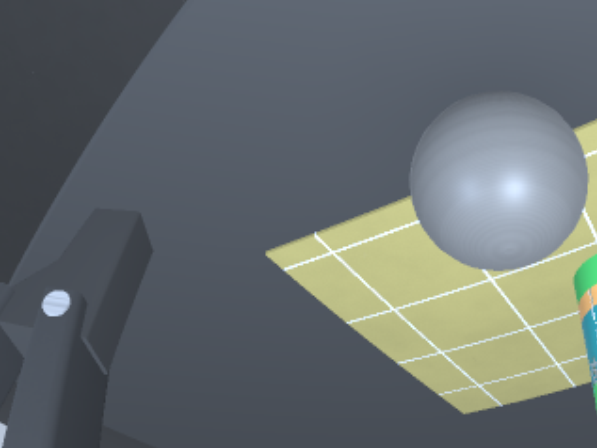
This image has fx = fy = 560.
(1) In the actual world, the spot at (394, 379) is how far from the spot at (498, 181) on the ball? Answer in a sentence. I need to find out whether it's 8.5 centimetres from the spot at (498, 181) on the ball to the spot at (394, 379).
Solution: The straight-line distance between the spot at (498, 181) on the ball and the spot at (394, 379) is 23.4 centimetres.
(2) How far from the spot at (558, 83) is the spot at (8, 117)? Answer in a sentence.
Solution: The straight-line distance between the spot at (8, 117) and the spot at (558, 83) is 138.8 centimetres.
